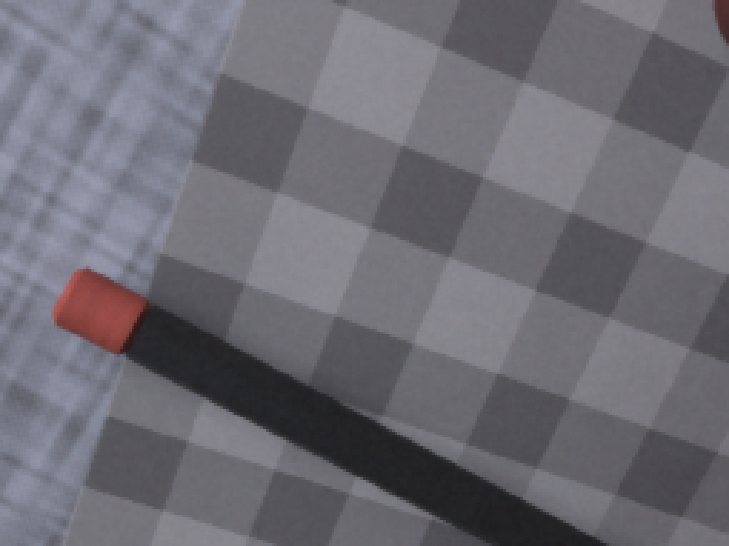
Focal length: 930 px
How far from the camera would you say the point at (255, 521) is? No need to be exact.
The point at (255, 521) sits 15 centimeters from the camera.
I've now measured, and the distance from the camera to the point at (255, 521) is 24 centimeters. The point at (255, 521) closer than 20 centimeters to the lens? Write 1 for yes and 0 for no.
0
